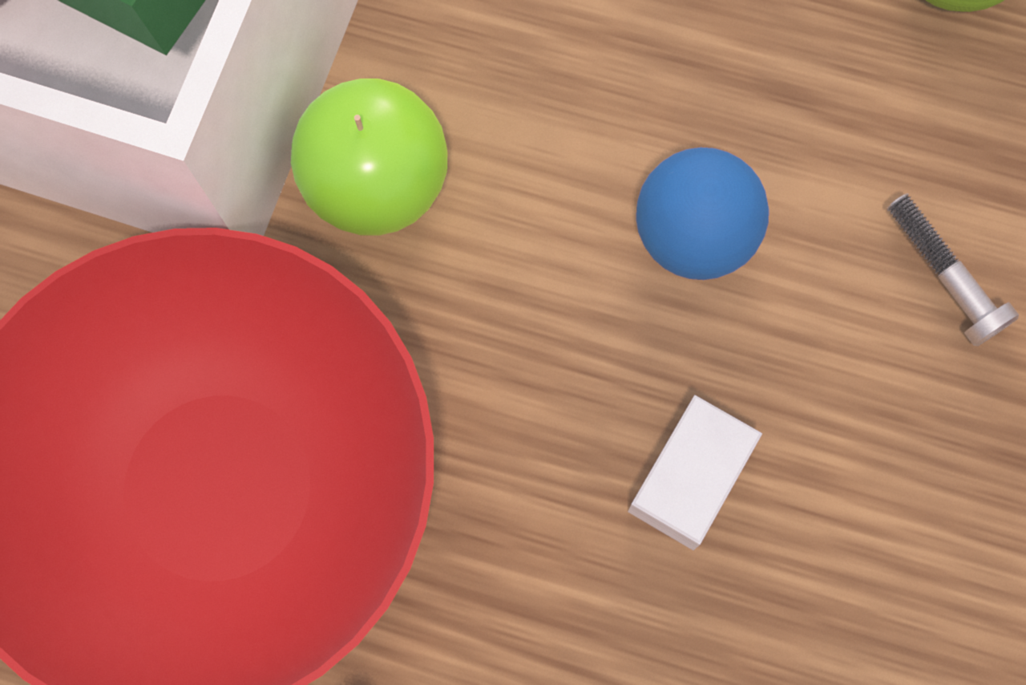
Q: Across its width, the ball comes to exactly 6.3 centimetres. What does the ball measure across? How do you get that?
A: Real size = 6.3 cm (your figure)
So the width is 6.3 cm.
